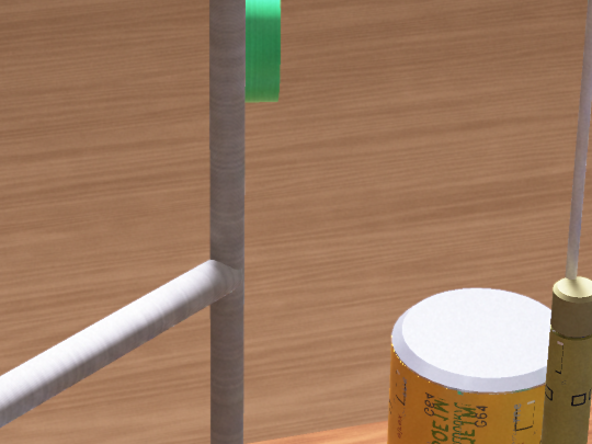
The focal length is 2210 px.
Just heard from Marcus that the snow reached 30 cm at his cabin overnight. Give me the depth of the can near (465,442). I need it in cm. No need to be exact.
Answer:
about 87 cm
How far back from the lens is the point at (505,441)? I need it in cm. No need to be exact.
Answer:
about 87 cm
